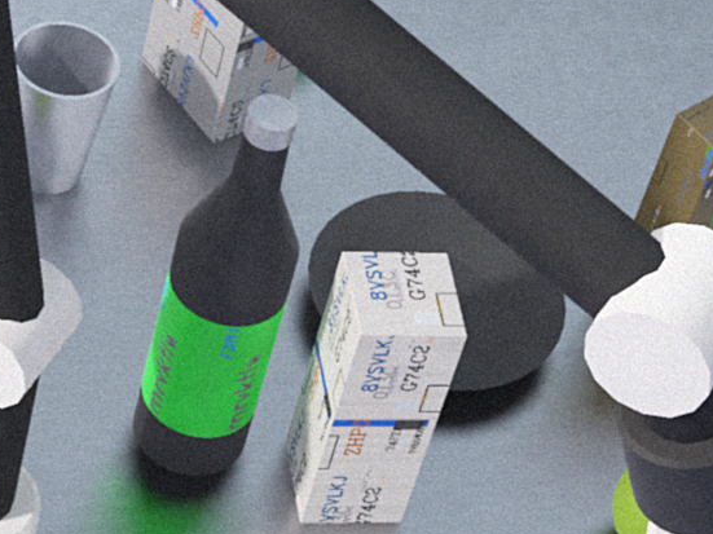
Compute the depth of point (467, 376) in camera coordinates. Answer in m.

It's roughly 2.15m from the lens.

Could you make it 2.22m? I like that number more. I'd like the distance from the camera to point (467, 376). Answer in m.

I'd estimate 2.15m.

